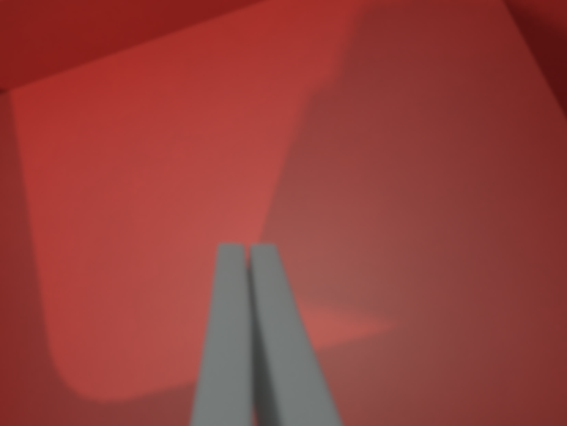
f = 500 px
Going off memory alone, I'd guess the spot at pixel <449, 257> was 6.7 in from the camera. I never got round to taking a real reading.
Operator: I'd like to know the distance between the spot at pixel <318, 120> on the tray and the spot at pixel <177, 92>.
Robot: Around 1.8 in
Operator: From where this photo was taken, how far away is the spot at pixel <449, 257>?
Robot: Around 5.6 in
